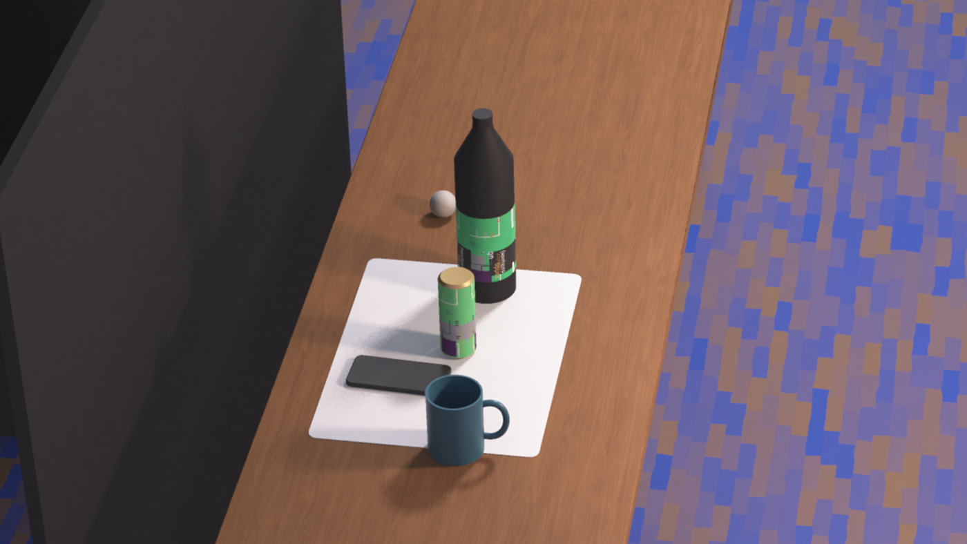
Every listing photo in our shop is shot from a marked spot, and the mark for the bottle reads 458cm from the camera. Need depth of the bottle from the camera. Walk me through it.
Depth ≈ 458.0 cm (from the question)
There's nothing to calculate: the depth is 458.0 cm.
